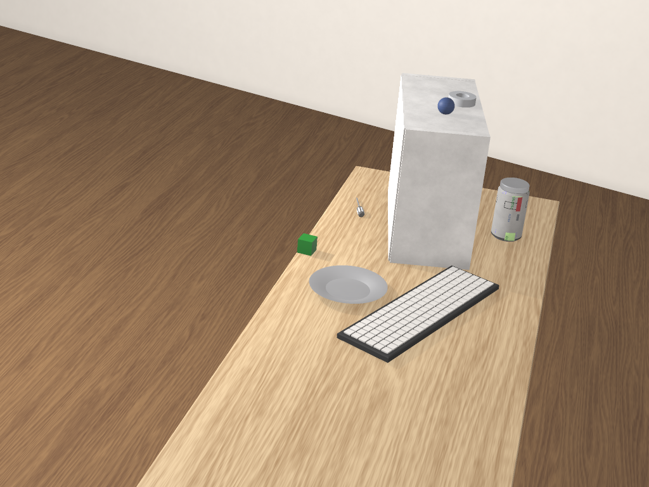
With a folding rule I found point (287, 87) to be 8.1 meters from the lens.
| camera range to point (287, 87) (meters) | 8.1 |
